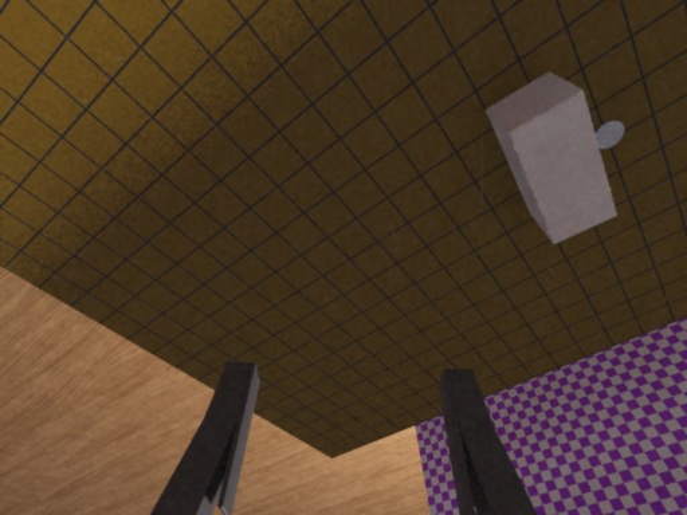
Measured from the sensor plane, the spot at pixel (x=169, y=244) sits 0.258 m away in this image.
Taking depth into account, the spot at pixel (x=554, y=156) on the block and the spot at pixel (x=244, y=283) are 0.206 m apart.
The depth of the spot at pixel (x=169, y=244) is 0.258 m.
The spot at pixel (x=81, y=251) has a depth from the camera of 0.26 m.
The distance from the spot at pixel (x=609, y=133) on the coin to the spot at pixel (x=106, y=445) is 2.051 m.
